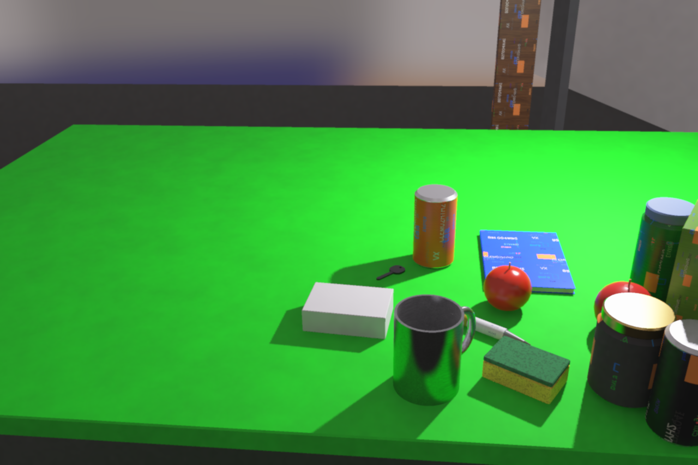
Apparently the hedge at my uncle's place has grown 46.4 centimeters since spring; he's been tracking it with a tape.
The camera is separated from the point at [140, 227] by 121.2 centimeters.
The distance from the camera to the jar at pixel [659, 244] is 89.6 centimeters.
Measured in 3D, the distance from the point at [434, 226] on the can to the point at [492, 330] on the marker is 20.7 centimeters.
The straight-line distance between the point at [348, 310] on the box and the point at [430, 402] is 18.1 centimeters.
